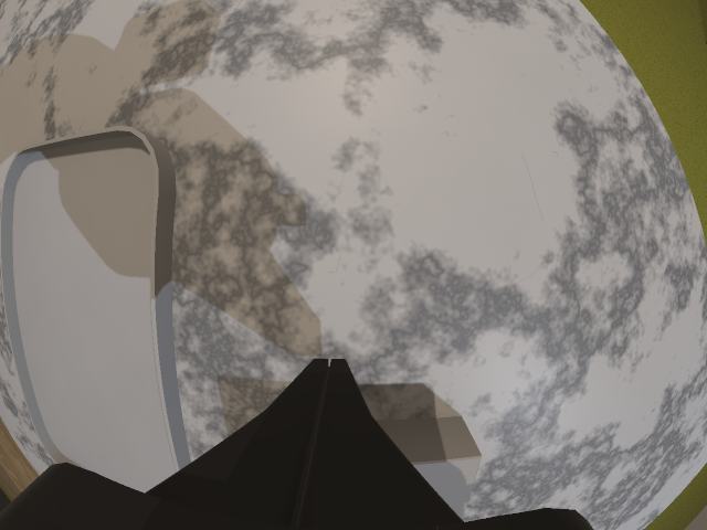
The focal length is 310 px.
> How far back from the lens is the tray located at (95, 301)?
0.139 m.
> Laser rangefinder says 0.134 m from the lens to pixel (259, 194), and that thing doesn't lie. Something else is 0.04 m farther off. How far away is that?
That comes to 0.174 m.
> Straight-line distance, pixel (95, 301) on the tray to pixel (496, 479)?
Straight line: 0.265 m.
